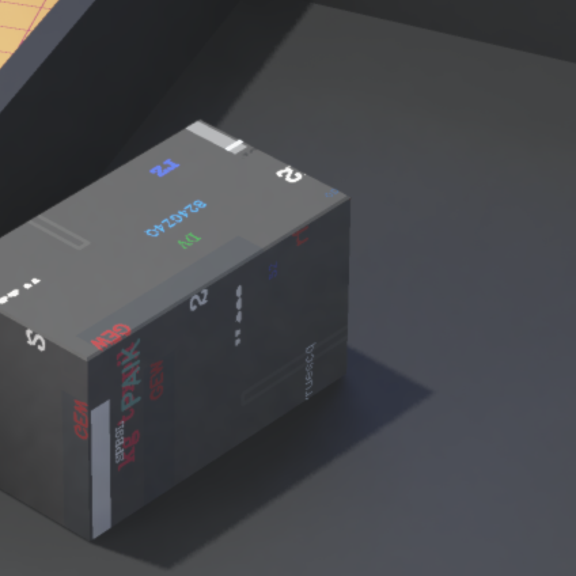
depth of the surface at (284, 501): 1.5 metres
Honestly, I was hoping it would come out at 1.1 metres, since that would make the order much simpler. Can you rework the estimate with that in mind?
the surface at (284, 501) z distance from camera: 1.5 metres
